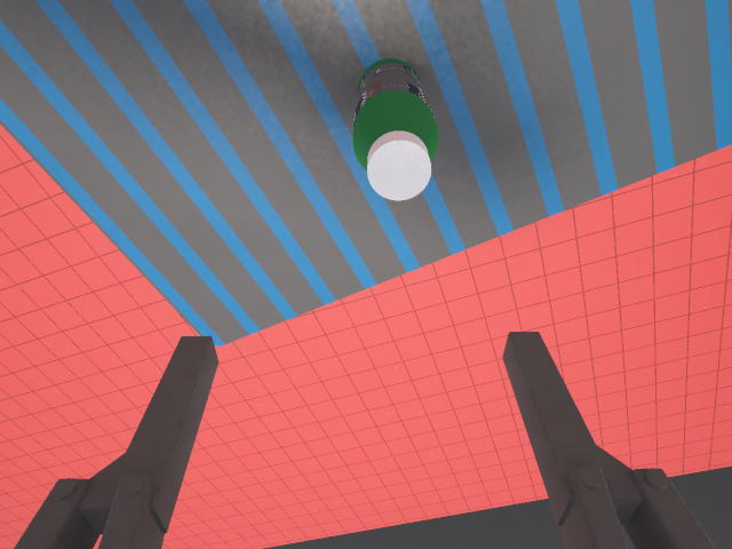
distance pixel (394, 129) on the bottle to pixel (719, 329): 41.8 cm
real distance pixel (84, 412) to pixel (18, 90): 35.7 cm
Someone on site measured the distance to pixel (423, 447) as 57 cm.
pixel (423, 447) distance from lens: 57 cm
